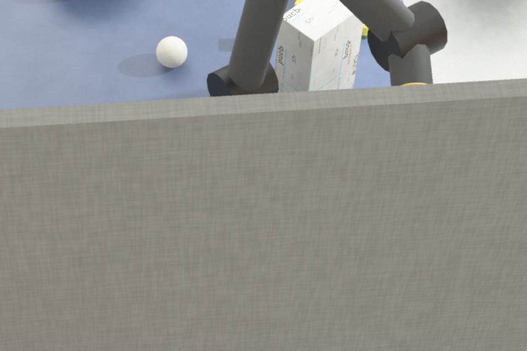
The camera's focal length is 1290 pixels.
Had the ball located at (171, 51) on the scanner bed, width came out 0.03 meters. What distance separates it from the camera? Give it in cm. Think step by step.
Real size = 3.0 cm, as given
Edge pixels: (156, 52), (187, 52)
Size in pixels = 187 - 156 = 31 px
Depth = focal length * real size / size in pixels = 1290 * 3.0 / 31 = 124.8 cm
